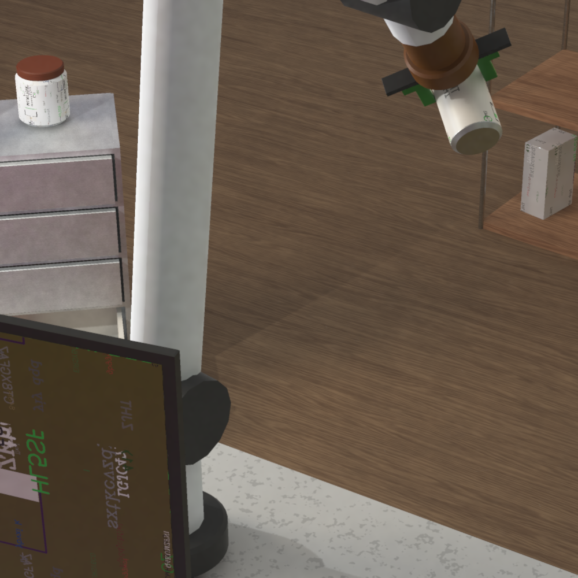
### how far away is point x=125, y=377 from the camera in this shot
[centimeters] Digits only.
108.6

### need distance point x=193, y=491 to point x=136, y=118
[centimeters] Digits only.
256.9

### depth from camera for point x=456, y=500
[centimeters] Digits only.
279.2

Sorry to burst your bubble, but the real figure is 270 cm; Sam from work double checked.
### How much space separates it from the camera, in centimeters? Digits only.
270

